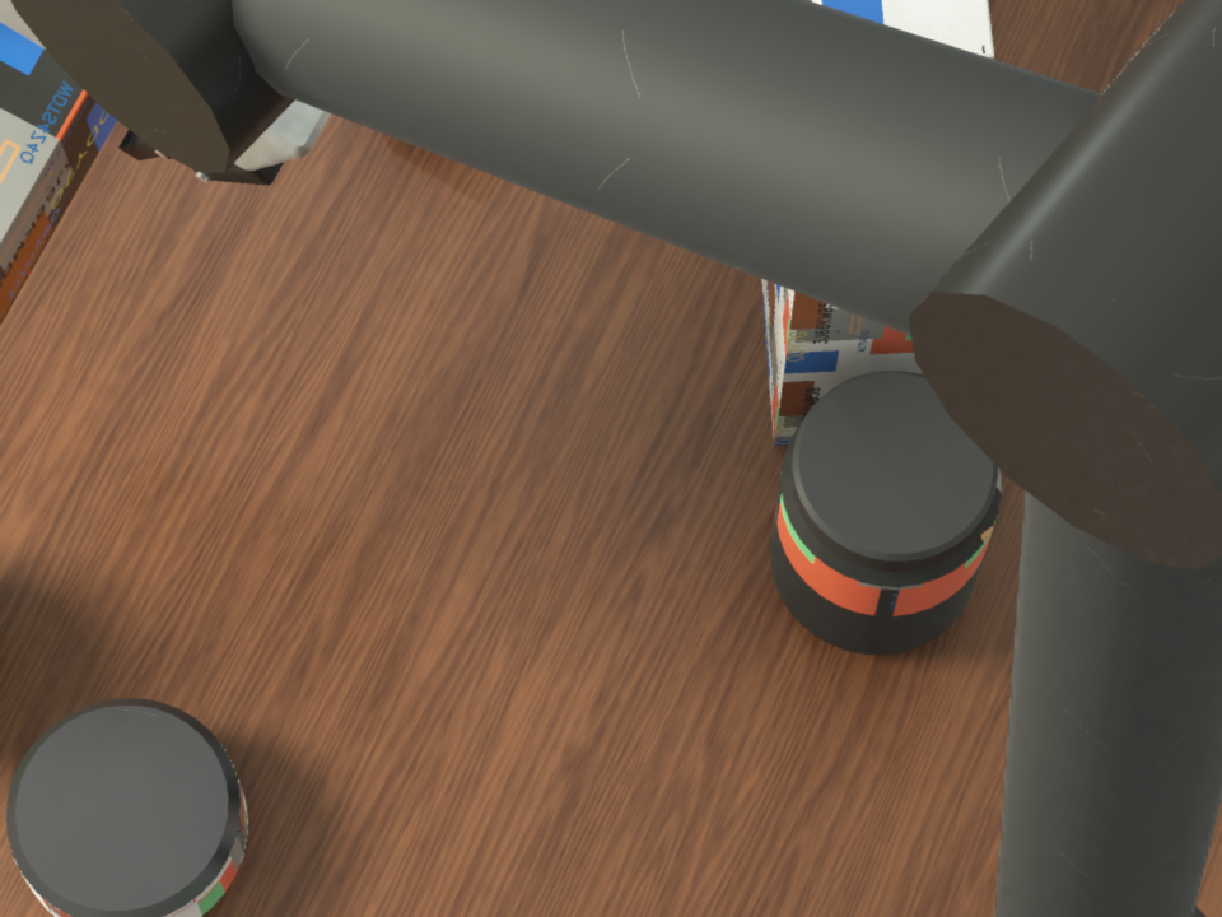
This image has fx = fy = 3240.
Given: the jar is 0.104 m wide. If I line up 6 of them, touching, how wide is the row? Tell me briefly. That comes to 0.624 m.
